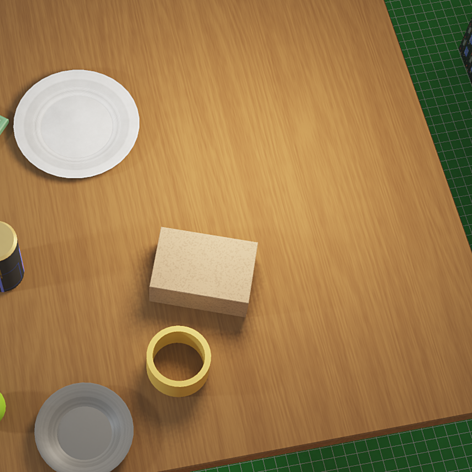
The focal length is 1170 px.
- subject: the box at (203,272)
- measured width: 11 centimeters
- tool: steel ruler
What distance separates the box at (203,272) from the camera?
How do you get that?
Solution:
Actual span = 11.0 cm (from the question)
Edges: (154, 263), (252, 279)
Span in the image = sqrt((252 - 154)^2 + (279 - 263)^2) = 99 px
Depth = focal length * actual span / span in the image = 1170 * 11.0 / 99 = 130.0 cm
